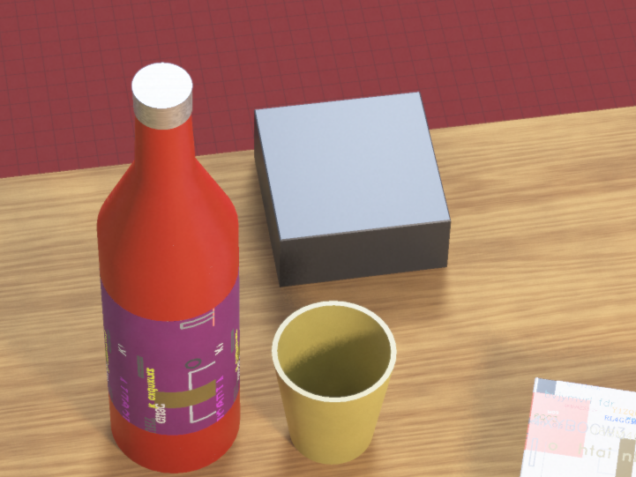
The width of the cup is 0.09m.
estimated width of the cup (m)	0.09
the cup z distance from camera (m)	2.26
